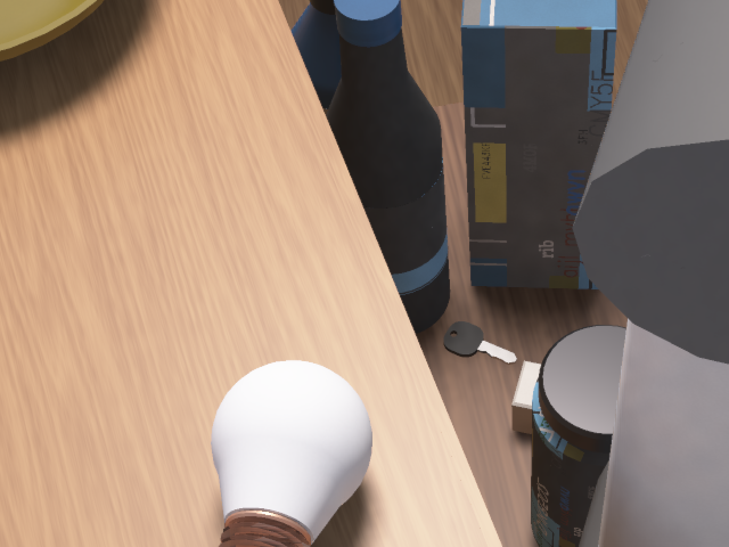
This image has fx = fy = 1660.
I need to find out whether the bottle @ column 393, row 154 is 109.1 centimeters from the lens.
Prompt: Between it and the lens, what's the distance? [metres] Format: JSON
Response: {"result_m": 0.798}

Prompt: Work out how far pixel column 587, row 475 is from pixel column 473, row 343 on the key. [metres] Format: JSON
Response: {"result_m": 0.182}

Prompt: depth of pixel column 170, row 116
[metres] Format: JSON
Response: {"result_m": 0.6}

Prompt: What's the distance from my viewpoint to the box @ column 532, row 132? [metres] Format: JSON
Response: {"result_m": 0.822}

